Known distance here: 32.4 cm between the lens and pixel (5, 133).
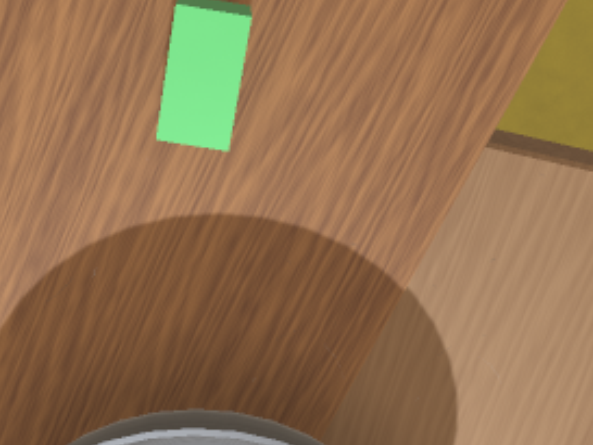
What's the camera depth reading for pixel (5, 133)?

32.4 cm

